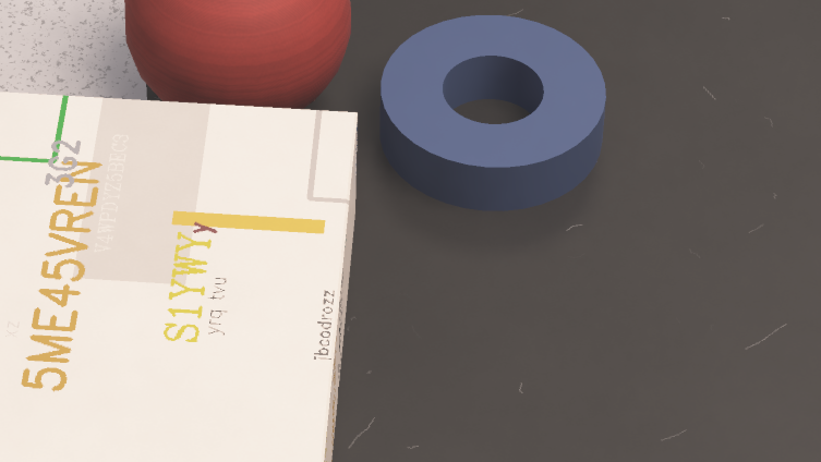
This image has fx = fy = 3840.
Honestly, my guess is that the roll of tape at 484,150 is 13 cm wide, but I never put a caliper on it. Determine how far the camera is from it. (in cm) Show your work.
Physical size ≈ 7.0 cm
Edge pixels: (381, 113), (604, 113)
Size in pixels = 604 - 381 = 223 px
Depth = focal length × physical size / size in pixels = 3840 × 7.0 / 223 = 120.5 cm
